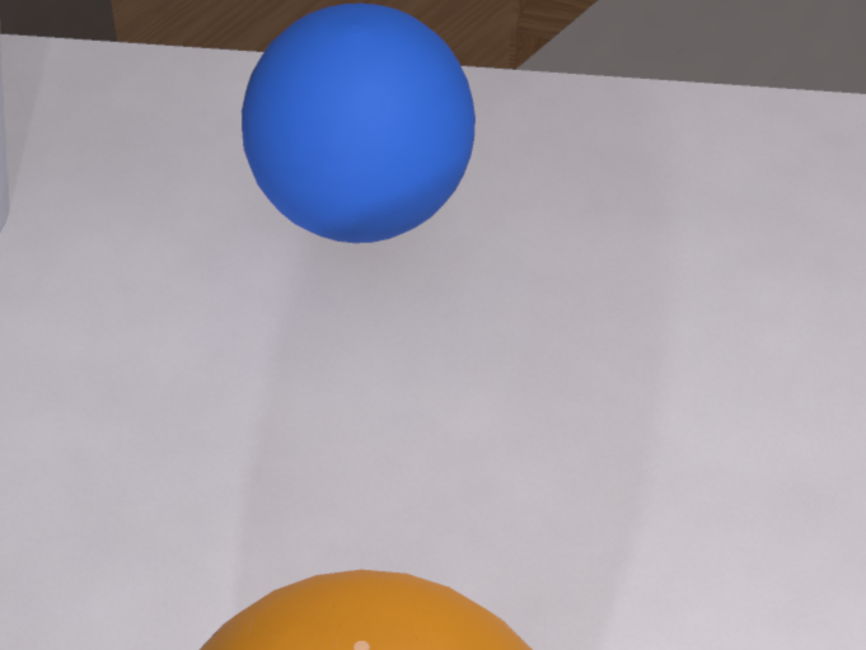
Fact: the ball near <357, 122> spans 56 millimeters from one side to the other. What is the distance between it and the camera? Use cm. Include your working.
True size ≈ 5.6 cm (as stated)
Edges: (242, 123), (474, 123)
Size in pixels = 474 - 242 = 232 px
Focal length ≈ 1750 px
Depth = focal length * true size / size in pixels = 1750 * 5.6 / 232 = 42.2 cm
